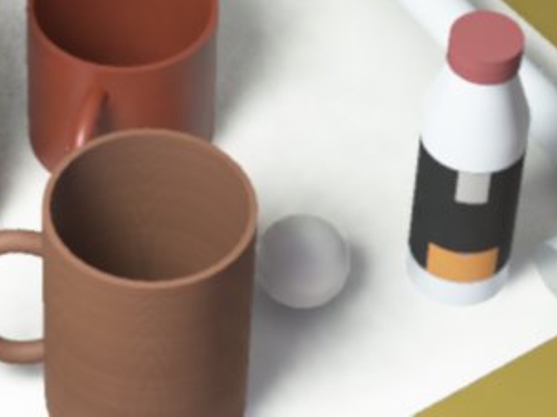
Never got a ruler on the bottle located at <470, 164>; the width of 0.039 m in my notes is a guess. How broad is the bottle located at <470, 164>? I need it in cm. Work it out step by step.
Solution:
Depth ≈ 117.8 cm
Opposite edges: (419, 152), (522, 164)
Apparent span = √((522 − 419)² + (164 − 152)²) = 104 px
Focal length ≈ 2900 px
Physical span = depth × apparent span ÷ focal length = 117.8 × 104 ÷ 2900 = 4.2 cm
